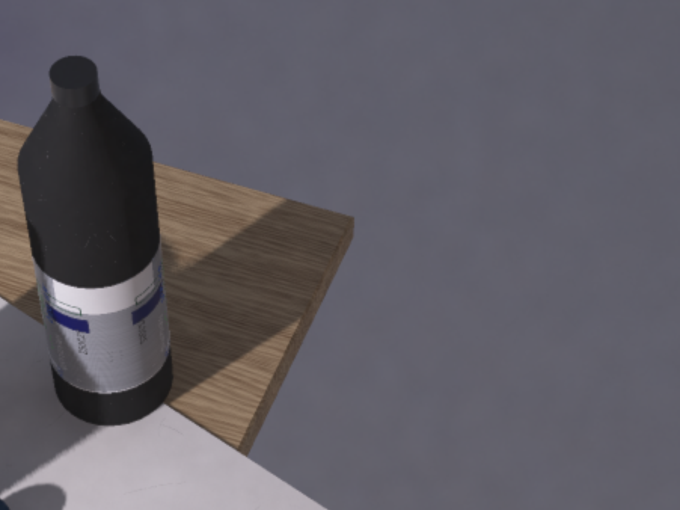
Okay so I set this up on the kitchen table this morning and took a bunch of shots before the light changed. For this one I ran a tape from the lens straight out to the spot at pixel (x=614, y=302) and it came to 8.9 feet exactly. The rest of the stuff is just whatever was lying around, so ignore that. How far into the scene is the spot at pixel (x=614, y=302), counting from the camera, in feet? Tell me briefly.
Based on your figure, 8.9 feet.

